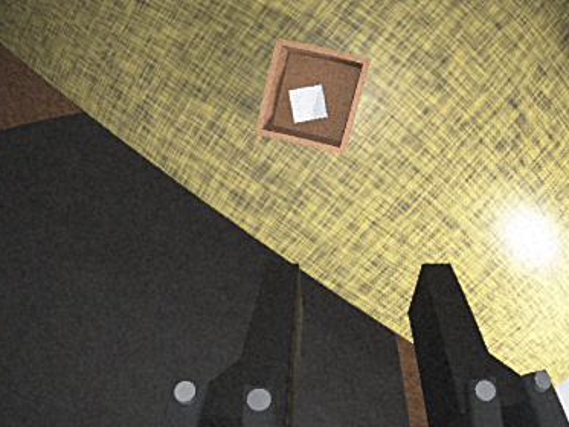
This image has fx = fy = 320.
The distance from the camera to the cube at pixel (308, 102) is 0.302 meters.
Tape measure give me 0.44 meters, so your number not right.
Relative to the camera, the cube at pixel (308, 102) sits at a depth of 0.44 meters.
